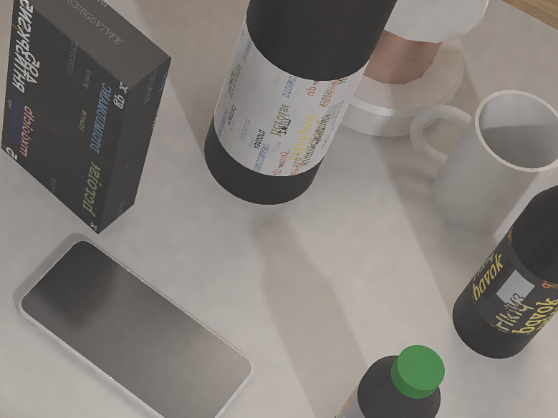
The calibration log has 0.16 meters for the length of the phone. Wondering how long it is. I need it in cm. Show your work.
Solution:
True size = 16.0 cm (your figure)
No estimate is needed, so the answer is 16.0 cm.
